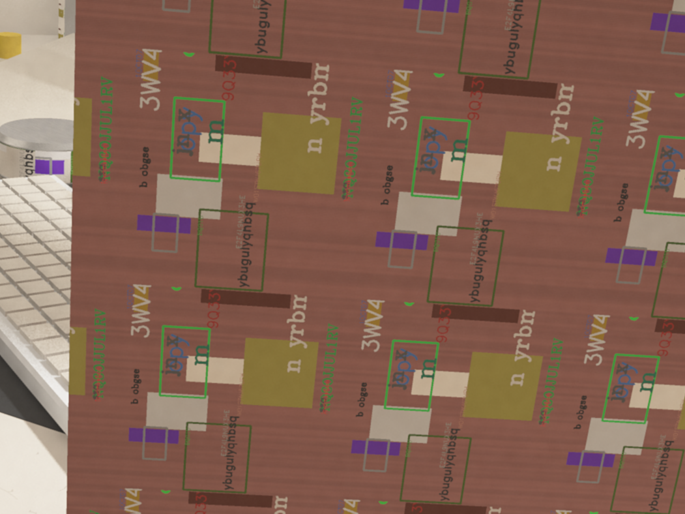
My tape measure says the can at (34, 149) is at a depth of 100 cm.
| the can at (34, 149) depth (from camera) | 100 cm. |
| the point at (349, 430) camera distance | 41 cm. |
